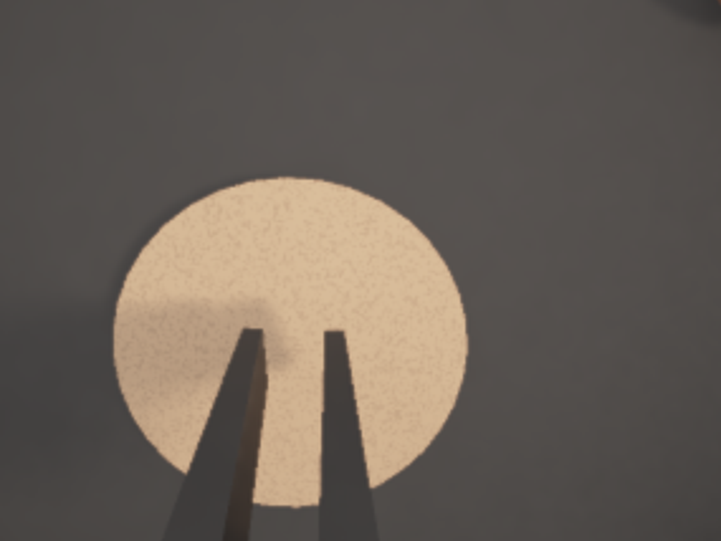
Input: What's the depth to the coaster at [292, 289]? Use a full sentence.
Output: The distance between the lens and the coaster at [292, 289] is 128 mm.
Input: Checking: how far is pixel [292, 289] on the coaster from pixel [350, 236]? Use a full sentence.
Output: The straight-line distance between pixel [292, 289] on the coaster and pixel [350, 236] is 19 mm.
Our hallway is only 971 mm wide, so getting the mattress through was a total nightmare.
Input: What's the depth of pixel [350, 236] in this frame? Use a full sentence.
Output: In camera coordinates, pixel [350, 236] has a depth of 127 mm.
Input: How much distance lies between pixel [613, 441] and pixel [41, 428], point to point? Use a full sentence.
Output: The 3D distance between pixel [613, 441] and pixel [41, 428] comes to 174 mm.
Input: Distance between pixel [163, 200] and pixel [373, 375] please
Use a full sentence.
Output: From pixel [163, 200] to pixel [373, 375] it is 68 mm.
